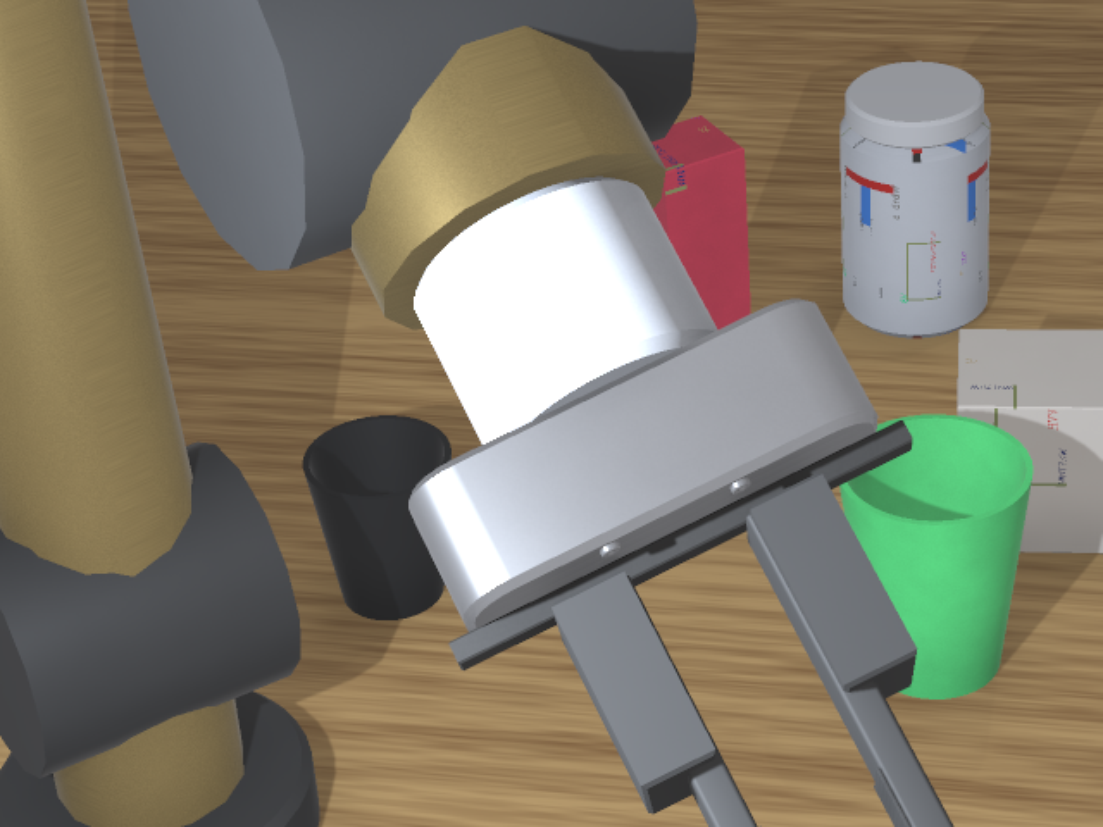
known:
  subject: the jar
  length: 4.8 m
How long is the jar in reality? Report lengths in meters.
Roughly 0.14 m. The 4.8 m figure must have the wrong number or unit.
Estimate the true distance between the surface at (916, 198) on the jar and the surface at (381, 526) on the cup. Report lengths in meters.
About 0.34 m.
